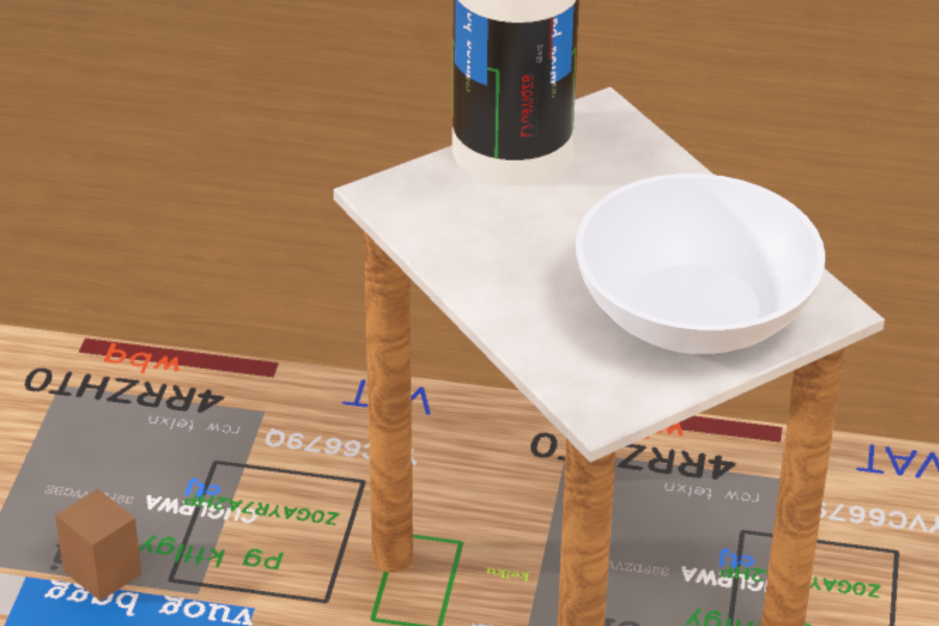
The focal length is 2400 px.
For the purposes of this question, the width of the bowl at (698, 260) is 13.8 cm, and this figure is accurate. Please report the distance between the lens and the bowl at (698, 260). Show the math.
Real span ≈ 13.8 cm (from the question)
Edges: (579, 263), (824, 263)
Apparent span = 824 - 579 = 245 px
Distance = focal length * real span / apparent span = 2400 * 13.8 / 245 = 135.2 cm
